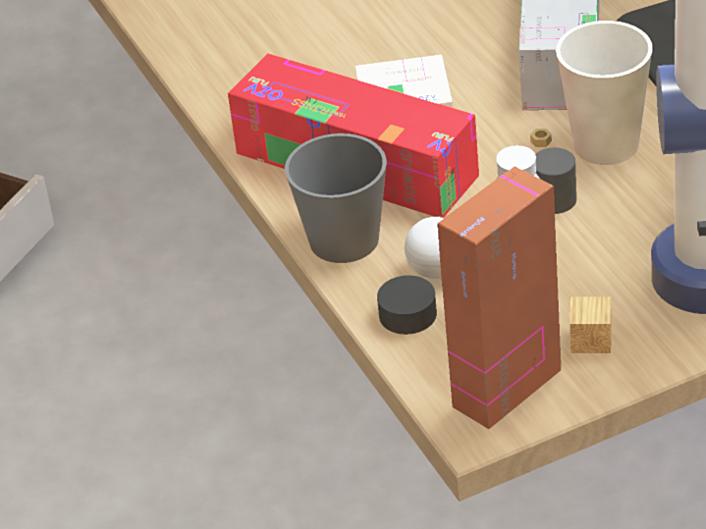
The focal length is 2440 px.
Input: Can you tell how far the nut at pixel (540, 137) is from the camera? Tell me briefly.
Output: Seen from the camera, the nut at pixel (540, 137) lies at a depth of 2.12 metres.
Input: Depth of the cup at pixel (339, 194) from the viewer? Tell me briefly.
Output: The range from the camera to the cup at pixel (339, 194) is 1.97 metres.
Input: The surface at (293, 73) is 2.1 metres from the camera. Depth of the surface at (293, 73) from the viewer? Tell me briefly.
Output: Seen from the camera, the surface at (293, 73) lies at a depth of 2.1 metres.
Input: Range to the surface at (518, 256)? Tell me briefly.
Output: The camera is separated from the surface at (518, 256) by 1.78 metres.
